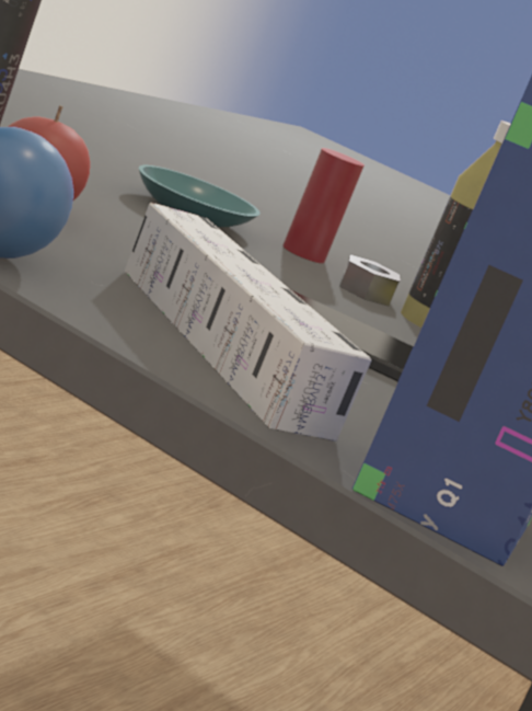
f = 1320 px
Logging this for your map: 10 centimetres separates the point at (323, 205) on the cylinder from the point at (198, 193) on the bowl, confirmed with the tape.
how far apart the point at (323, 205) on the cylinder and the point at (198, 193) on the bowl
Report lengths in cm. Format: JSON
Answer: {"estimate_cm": 10}
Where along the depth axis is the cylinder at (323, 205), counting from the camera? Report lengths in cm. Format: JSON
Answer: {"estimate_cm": 95}
